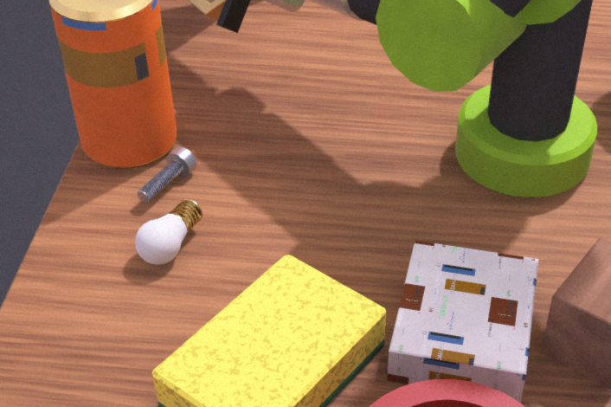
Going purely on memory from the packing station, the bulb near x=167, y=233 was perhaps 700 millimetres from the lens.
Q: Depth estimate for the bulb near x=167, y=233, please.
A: 616 millimetres
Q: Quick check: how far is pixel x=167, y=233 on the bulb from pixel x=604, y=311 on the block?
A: 257 millimetres
